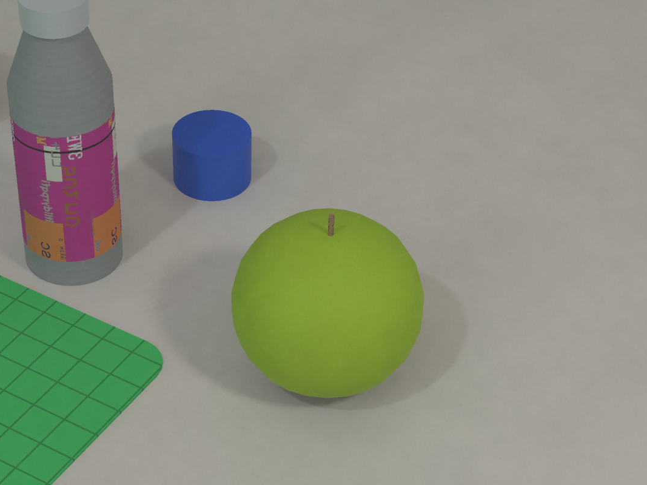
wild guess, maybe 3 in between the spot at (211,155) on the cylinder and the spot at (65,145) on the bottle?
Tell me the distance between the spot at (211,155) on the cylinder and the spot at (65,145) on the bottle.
4 in
